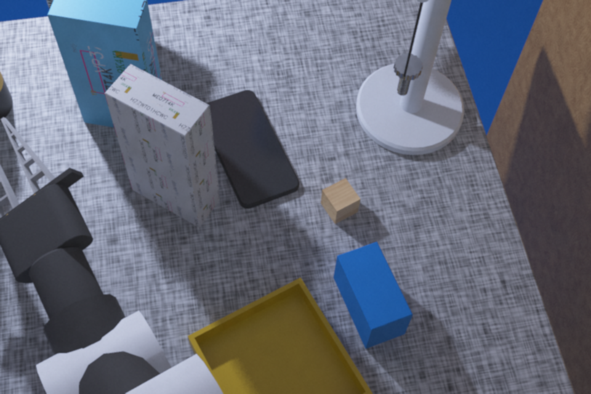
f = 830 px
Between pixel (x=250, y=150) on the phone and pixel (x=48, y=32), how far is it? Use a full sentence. The straight-line distance between pixel (x=250, y=150) on the phone and pixel (x=48, y=32) is 30.3 cm.
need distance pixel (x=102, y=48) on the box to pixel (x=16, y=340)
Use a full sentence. The segment joining pixel (x=102, y=48) on the box and pixel (x=16, y=340) has a length of 30.3 cm.
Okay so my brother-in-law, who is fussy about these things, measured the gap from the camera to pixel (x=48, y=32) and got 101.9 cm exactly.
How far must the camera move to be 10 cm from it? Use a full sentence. That would be 91.9 cm.
